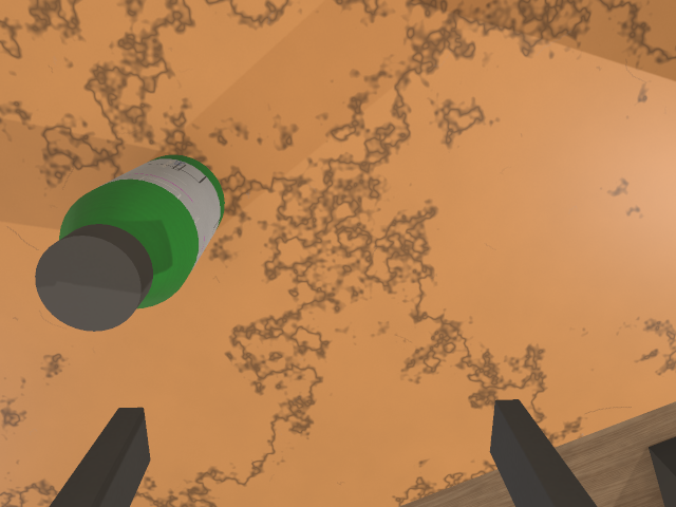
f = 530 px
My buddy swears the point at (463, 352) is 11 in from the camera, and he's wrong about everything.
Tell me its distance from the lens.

Somewhere near 11.7 in.

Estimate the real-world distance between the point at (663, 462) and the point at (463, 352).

40.9 in or so.

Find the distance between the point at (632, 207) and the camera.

Roughly 10.9 in.

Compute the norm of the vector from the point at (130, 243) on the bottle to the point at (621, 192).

The distance is about 9.5 in.

